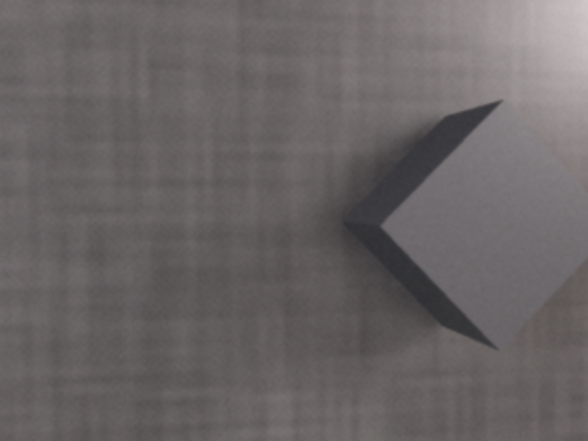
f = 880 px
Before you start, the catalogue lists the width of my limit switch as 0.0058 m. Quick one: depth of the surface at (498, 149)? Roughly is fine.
approximately 0.19 m
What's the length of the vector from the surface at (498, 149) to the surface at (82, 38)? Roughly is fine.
approximately 0.1 m
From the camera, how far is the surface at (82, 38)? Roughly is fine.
approximately 0.21 m
